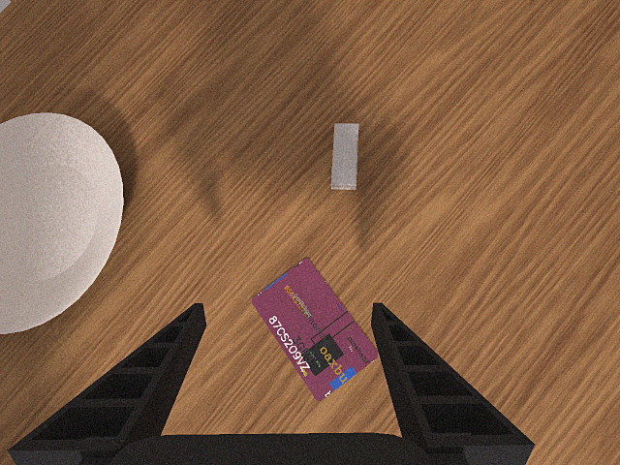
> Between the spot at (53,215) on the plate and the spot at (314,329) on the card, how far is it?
Going straight from the spot at (314,329) on the card to the spot at (53,215) on the plate covers 24.3 cm.
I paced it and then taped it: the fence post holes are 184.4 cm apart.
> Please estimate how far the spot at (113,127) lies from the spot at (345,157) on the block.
The spot at (345,157) on the block and the spot at (113,127) are 21.3 cm apart.
